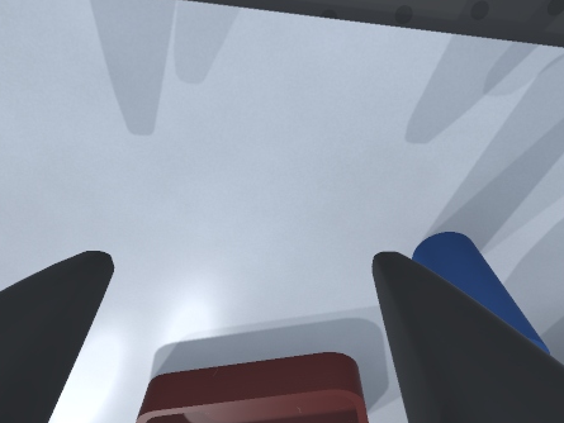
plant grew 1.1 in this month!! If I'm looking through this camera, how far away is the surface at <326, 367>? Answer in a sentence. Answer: The camera sees the surface at <326, 367> at a depth of 6.1 in.
